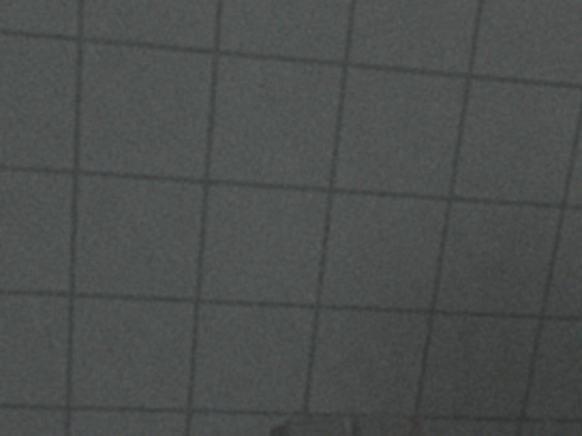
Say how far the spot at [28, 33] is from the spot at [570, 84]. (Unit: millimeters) about 113 mm
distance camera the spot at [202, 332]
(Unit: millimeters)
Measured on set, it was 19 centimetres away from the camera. 190 mm
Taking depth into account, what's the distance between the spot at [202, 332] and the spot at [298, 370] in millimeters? about 26 mm
